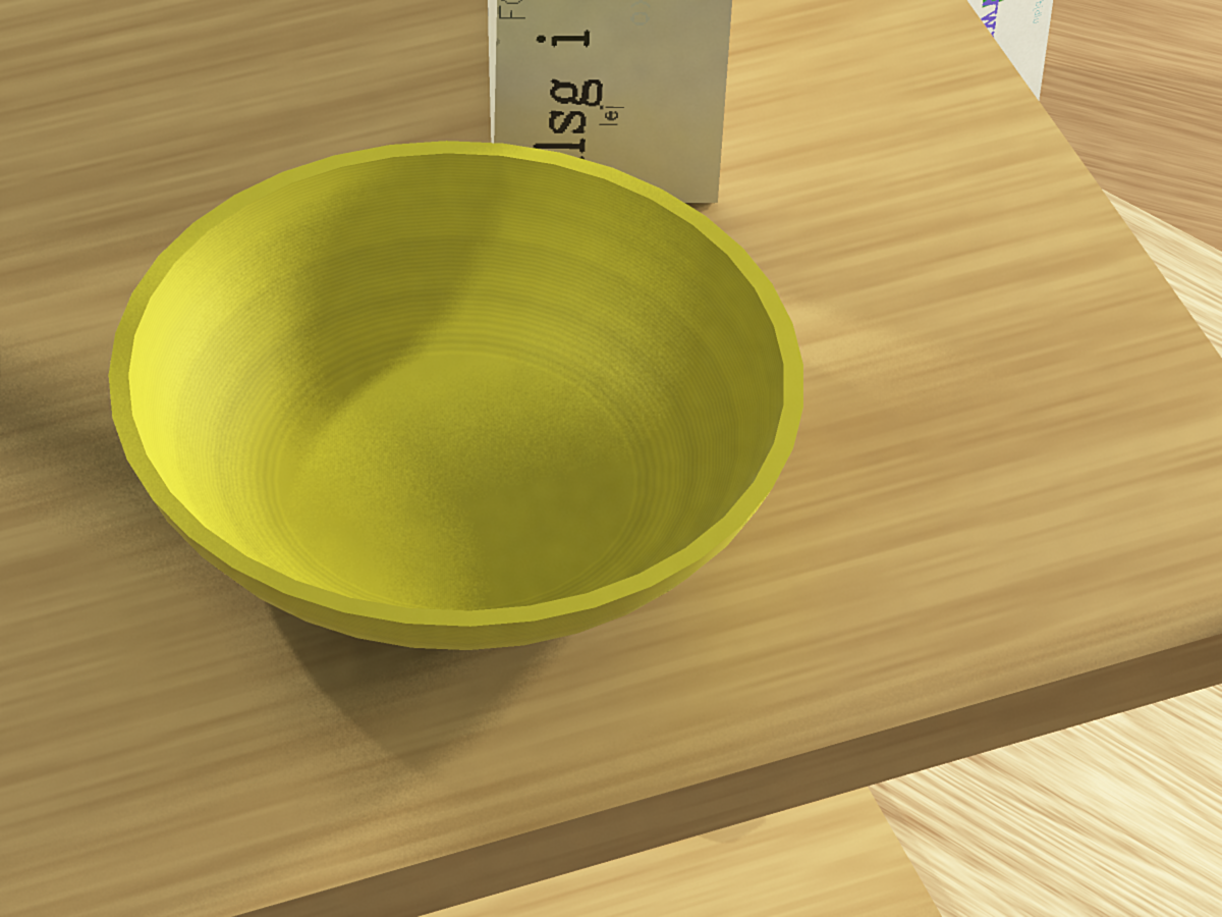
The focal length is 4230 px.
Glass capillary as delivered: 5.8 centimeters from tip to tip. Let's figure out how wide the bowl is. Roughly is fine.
I'd put it at 10 centimeters.
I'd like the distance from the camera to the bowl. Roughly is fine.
That's 67 centimeters.
